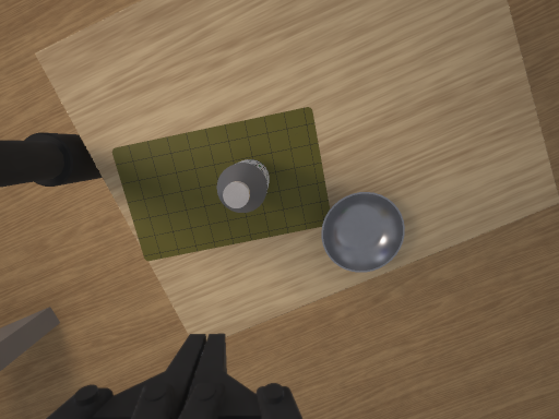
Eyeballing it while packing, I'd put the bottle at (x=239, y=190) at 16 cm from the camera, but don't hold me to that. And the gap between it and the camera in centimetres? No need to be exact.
The camera is 36 cm from the bottle at (x=239, y=190).
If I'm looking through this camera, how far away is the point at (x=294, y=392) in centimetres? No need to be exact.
About 157 cm from the camera.
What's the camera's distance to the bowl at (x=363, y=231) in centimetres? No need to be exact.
Looks like 57 cm.
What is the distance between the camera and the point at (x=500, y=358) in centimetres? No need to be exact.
154 cm, roughly.
